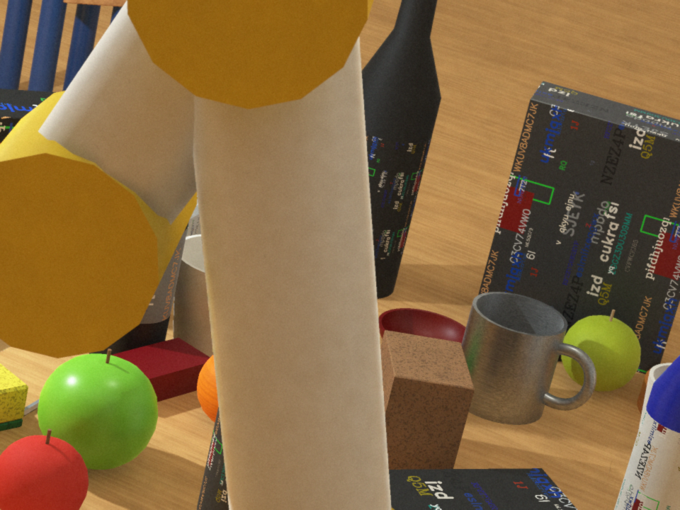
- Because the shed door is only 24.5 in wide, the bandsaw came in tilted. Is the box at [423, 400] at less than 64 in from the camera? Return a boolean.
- true
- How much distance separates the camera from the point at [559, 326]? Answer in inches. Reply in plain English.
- Depth: 61.5 in.
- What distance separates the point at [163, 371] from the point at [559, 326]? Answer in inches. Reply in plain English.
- I get 13.1 in.
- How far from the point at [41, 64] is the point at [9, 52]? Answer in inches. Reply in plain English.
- Close to 3.7 in.
